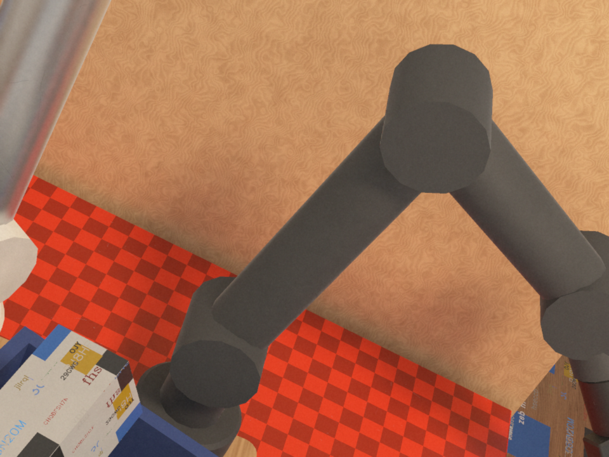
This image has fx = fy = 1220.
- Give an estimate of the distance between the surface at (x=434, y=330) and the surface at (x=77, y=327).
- 39.4 cm
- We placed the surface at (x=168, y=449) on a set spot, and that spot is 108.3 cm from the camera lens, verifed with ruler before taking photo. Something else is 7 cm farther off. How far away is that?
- 115.3 cm
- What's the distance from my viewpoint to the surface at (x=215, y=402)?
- 110.6 cm
